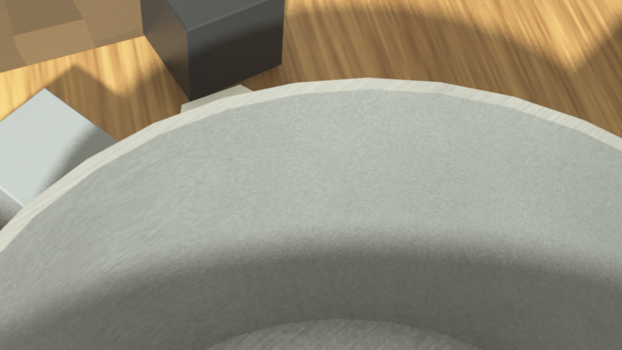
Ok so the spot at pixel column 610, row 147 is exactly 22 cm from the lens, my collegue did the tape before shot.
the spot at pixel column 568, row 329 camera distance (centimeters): 26.8
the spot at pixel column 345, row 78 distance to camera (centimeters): 35.5
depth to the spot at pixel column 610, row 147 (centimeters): 22
